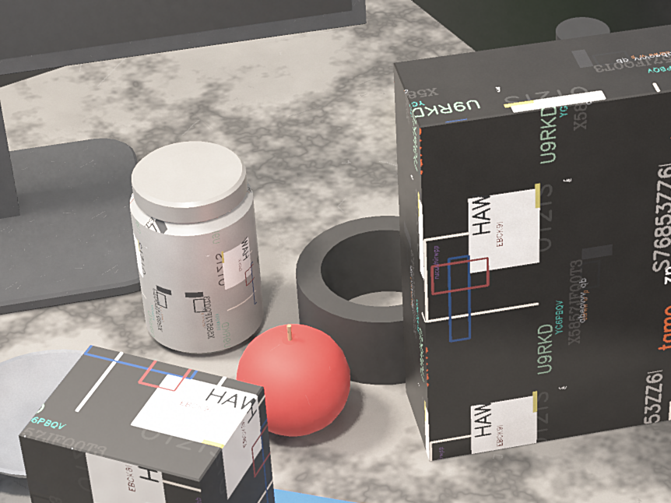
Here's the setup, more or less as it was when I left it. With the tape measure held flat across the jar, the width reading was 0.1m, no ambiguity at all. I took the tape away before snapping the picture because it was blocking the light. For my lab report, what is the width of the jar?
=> 0.1m
